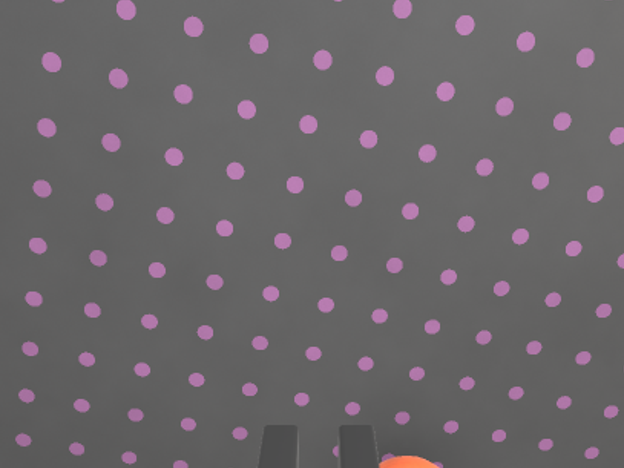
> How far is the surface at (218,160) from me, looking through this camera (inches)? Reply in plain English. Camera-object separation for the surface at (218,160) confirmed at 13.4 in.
The depth is 13.4 in.
